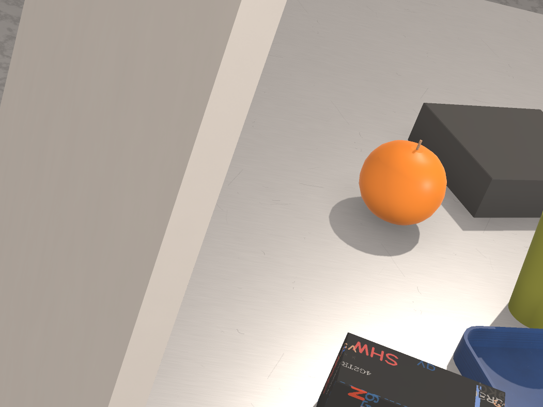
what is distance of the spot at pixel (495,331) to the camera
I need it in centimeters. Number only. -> 110.4
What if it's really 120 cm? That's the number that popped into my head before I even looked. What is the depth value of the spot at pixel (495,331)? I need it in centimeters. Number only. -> 110.4
